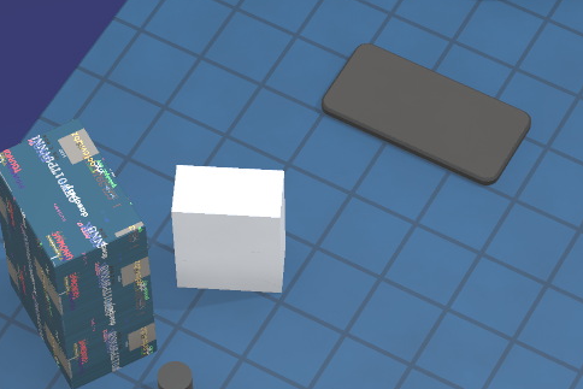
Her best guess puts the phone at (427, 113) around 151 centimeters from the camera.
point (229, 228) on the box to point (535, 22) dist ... 33 centimeters
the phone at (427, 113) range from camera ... 201 centimeters
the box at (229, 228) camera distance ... 187 centimeters
